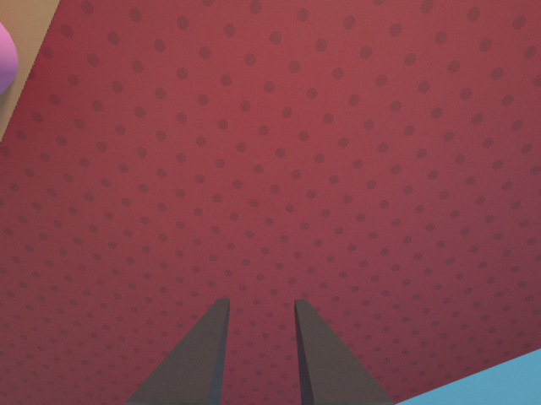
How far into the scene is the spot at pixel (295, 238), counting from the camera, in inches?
about 8.7 inches

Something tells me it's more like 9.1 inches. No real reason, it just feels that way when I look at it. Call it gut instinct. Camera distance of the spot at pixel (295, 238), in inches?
about 8.7 inches

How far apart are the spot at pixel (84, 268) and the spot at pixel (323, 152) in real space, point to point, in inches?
about 8.2 inches

